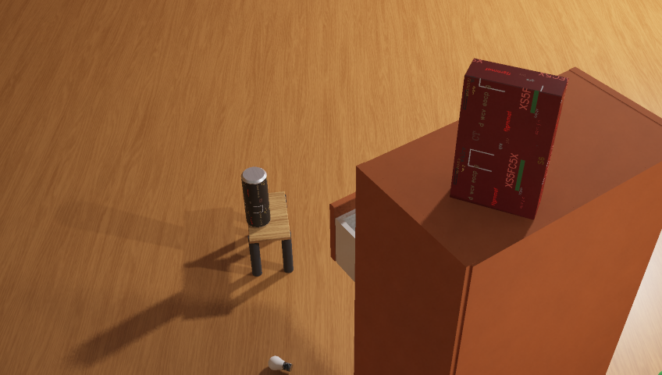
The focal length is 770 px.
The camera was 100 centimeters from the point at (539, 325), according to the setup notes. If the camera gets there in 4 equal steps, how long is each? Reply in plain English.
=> Going by the figure you gave, it's 25 centimeters.
